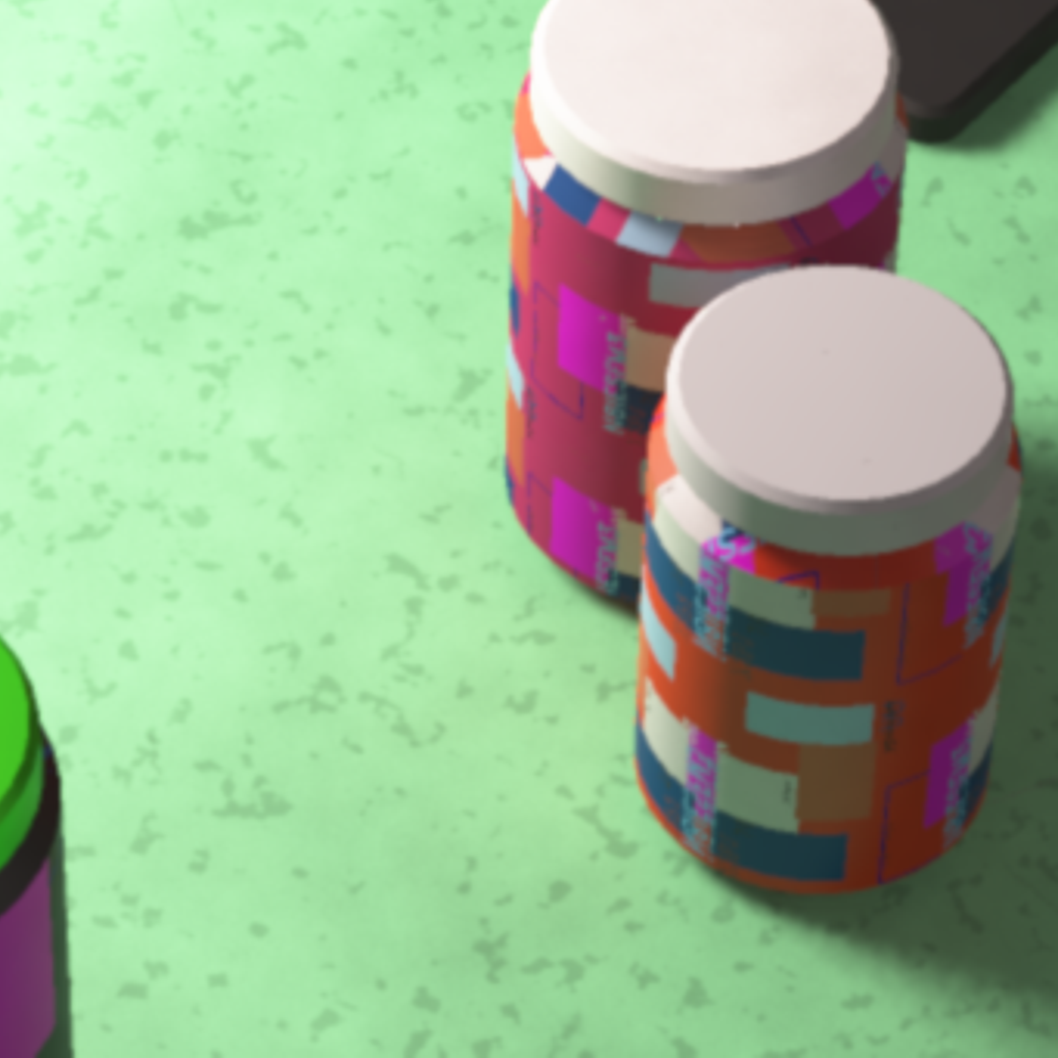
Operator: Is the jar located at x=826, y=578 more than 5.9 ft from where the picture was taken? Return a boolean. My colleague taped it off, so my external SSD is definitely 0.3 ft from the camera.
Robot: false
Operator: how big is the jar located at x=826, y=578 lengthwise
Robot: Around 0.4 ft long.
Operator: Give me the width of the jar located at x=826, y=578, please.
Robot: I'd estimate 0.2 ft.
